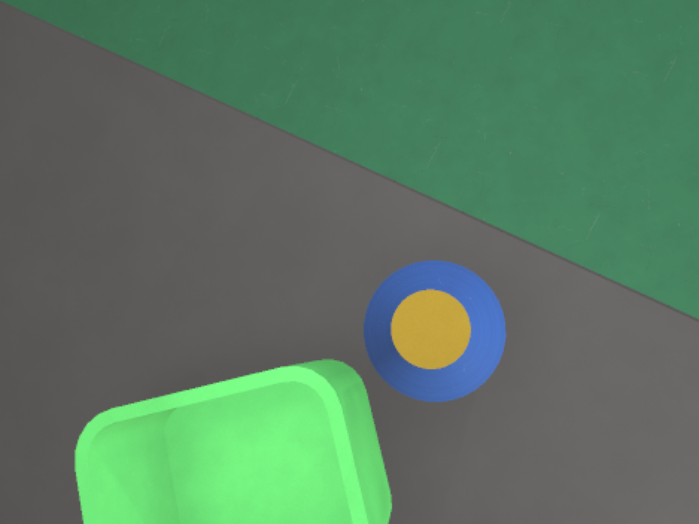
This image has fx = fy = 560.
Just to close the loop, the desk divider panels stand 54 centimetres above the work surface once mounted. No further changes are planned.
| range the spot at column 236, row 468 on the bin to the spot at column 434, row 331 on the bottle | 19 centimetres |
